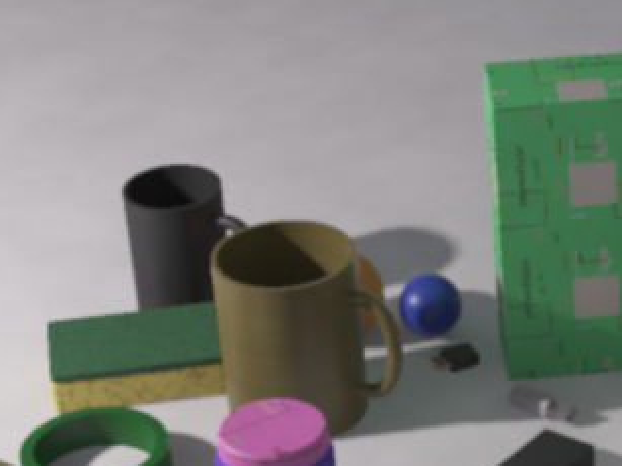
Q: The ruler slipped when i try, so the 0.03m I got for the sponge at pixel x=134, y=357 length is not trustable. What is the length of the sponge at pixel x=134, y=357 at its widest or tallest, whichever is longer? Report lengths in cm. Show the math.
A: Distance ≈ 189.0 cm
Edge pixels: (50, 368), (219, 348)
Size in pixels = √((219 - 50)² + (368 - 348)²) = 170 px
Focal length ≈ 2910 px
Real size = distance · size in pixels / focal length = 189.0 · 170 / 2910 = 11.0 cm
